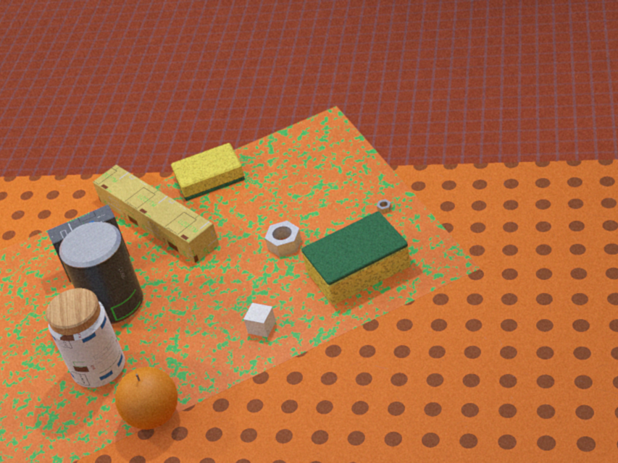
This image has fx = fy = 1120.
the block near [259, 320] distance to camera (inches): 50.5
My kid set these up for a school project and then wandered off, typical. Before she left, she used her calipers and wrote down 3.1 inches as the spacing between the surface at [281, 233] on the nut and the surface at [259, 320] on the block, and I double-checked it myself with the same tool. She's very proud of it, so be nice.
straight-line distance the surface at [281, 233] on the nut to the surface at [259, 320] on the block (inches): 3.1
